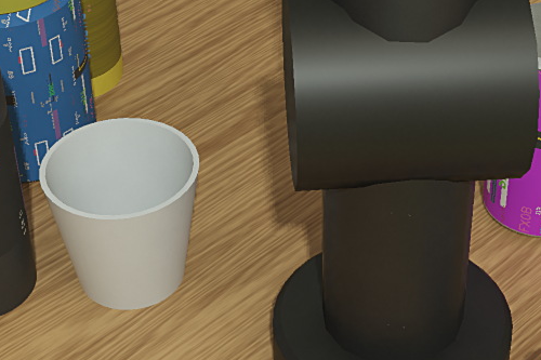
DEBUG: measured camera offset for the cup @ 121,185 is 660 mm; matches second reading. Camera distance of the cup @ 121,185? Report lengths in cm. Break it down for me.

Distance = 66.0 cm (from the question)
Answer: 66.0 cm
